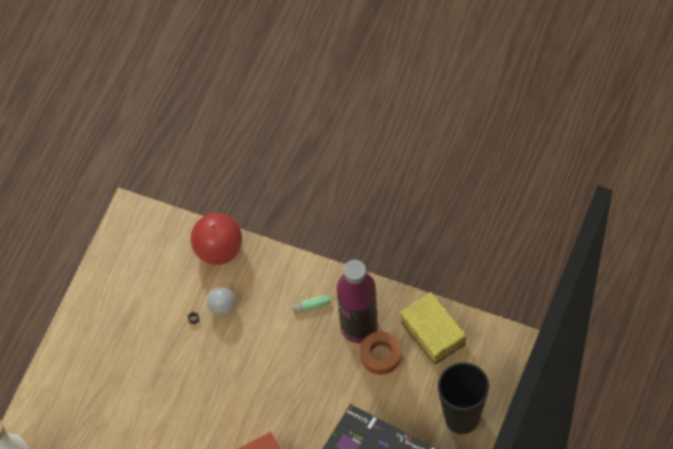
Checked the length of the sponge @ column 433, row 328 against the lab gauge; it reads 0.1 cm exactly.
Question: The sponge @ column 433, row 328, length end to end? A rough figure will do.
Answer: I think there's been a mix-up: it looks like 0.1 m, not 0.1 cm.

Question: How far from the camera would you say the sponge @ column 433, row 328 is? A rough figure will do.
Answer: 2.7 m

